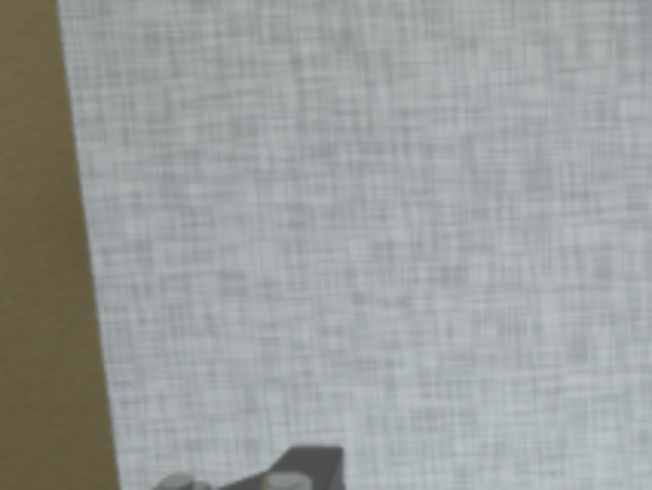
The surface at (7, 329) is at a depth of 1623mm.
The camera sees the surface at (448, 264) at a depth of 530mm.
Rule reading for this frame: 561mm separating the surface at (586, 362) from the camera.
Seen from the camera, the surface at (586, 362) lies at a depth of 561mm.
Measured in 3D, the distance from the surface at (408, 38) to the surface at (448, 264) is 117mm.
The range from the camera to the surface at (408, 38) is 538mm.
